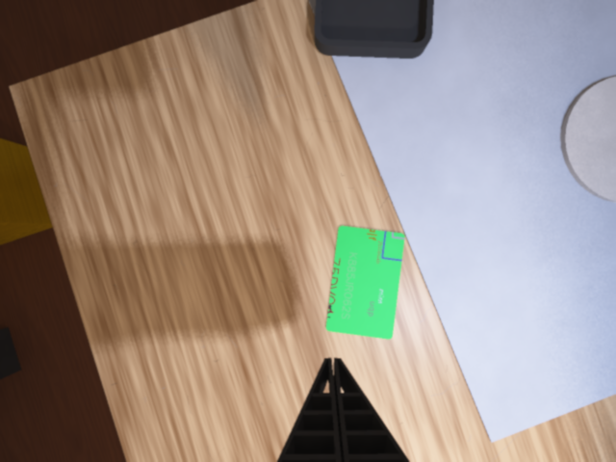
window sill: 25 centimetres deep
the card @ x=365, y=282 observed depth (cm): 23
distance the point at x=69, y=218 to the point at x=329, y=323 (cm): 23
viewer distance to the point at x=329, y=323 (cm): 23
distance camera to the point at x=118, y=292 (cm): 23
